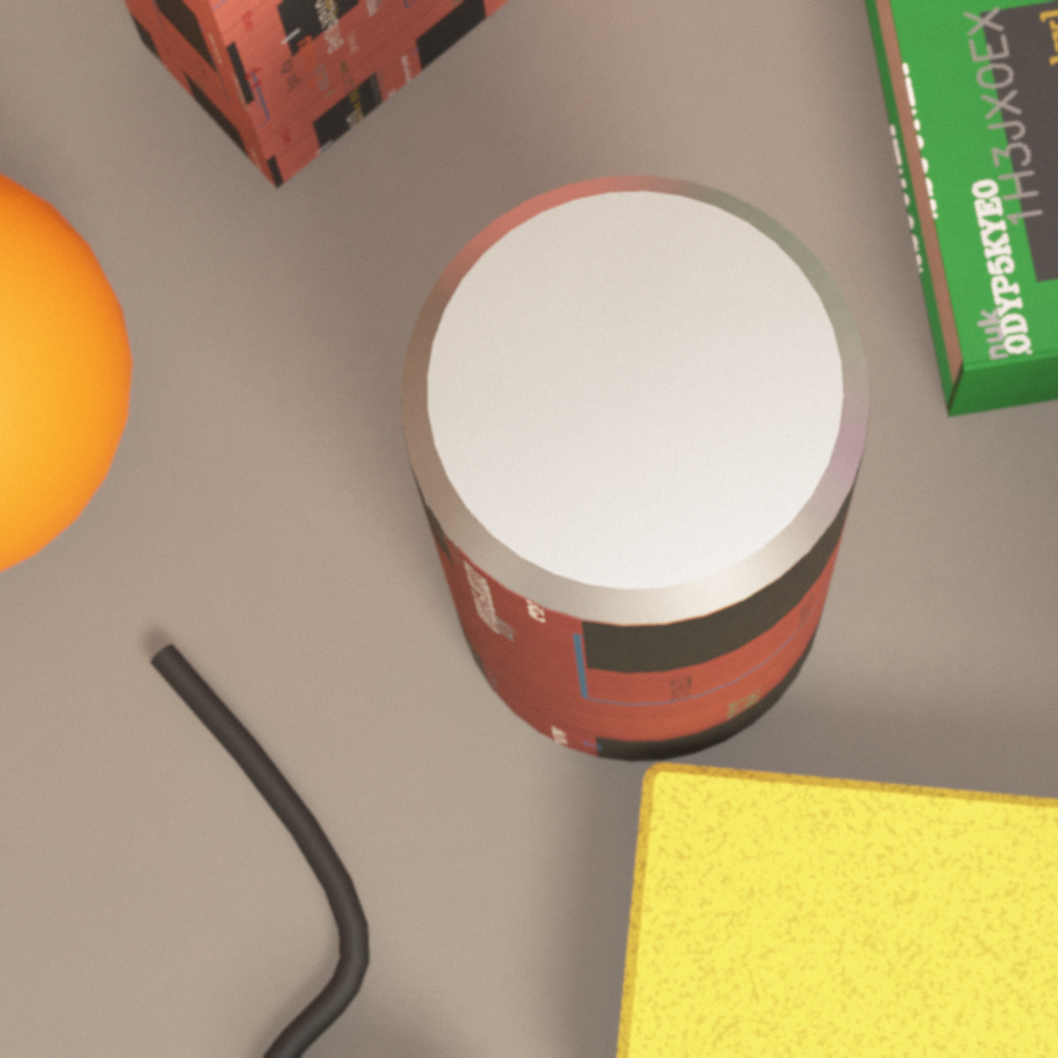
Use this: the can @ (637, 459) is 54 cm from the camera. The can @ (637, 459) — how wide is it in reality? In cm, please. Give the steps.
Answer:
Distance ≈ 54.0 cm (given)
Edge pixels: (402, 407), (845, 521)
Size in pixels = √((845 - 402)² + (521 - 407)²) = 457 px
Focal length ≈ 2840 px
Real size = distance · size in pixels / focal length = 54.0 · 457 / 2840 = 8.7 cm
